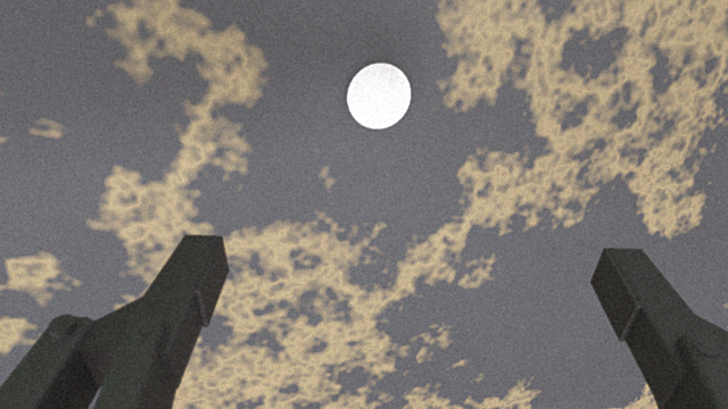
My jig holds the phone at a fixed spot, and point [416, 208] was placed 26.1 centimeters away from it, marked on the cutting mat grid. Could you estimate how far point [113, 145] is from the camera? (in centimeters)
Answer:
20.9 centimeters
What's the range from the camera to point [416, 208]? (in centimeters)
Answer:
26.1 centimeters
